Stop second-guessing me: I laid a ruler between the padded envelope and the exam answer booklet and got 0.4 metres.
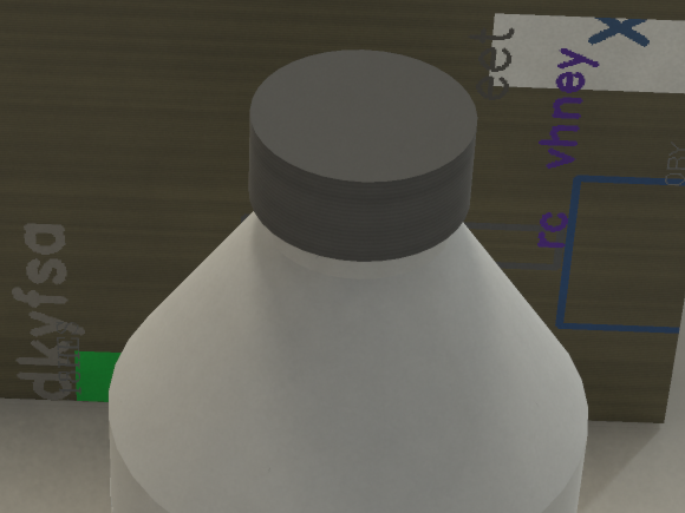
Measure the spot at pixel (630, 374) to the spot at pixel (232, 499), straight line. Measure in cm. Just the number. 20.1
